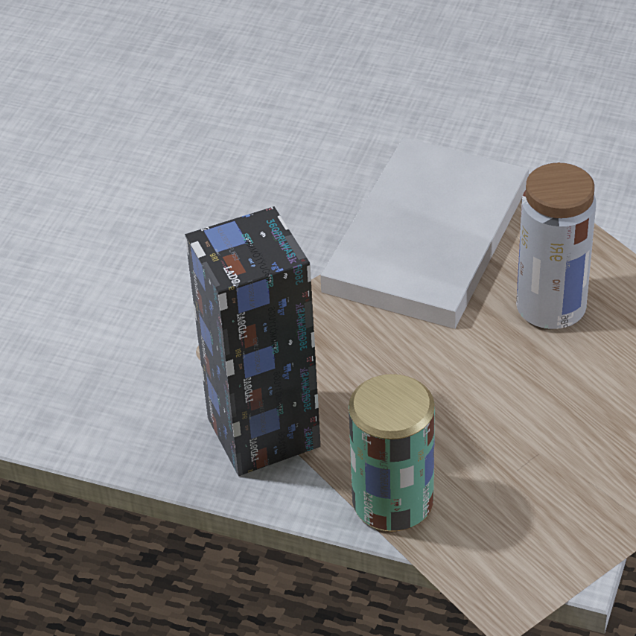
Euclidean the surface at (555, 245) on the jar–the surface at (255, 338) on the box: 0.29 m
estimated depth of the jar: 1.53 m
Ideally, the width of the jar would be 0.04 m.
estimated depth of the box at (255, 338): 1.39 m
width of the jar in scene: 0.06 m
